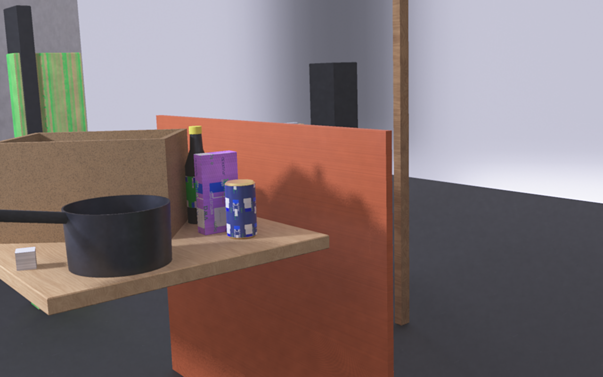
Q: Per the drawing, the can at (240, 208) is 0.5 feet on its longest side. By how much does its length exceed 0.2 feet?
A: 0.3 feet.
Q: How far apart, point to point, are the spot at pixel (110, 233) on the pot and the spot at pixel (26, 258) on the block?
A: 0.8 feet.
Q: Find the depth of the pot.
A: 4.7 feet.
